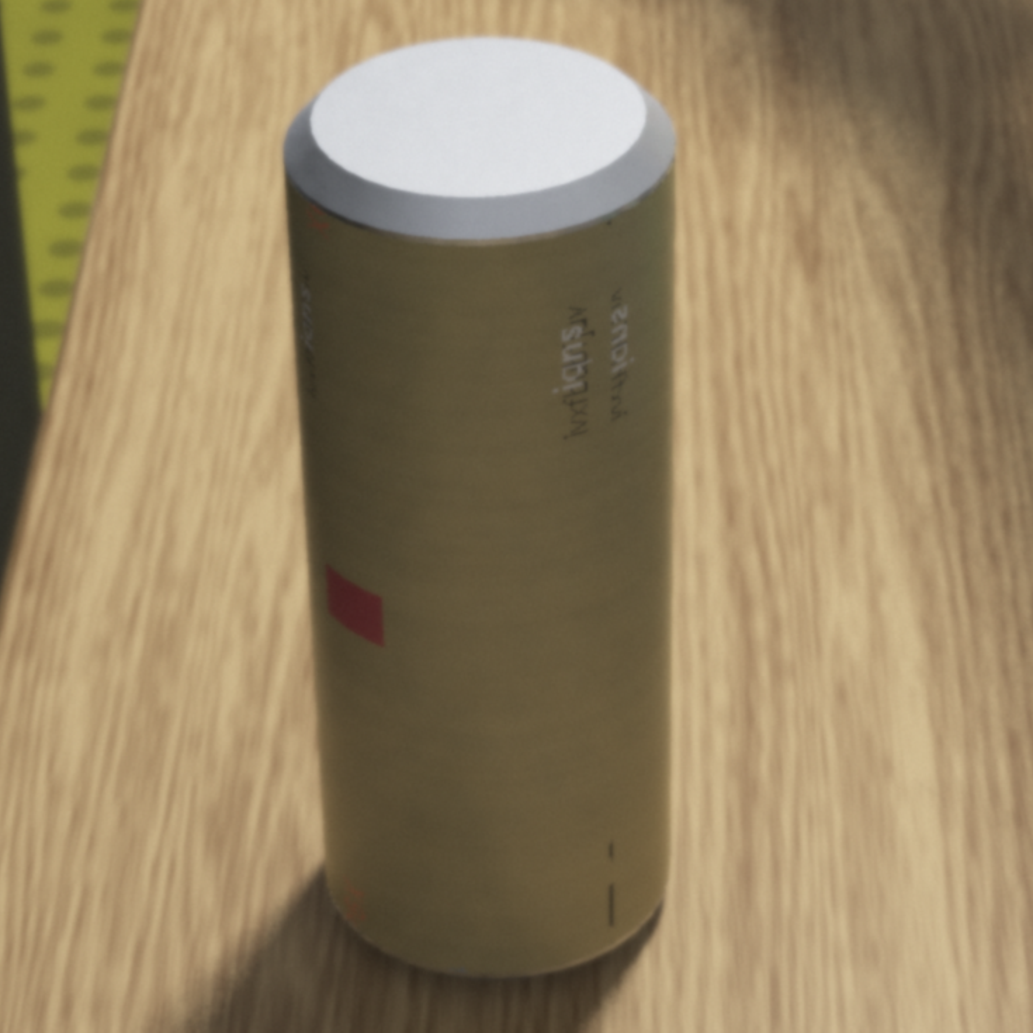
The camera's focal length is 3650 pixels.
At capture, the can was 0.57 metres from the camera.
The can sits 0.57 metres from the camera.
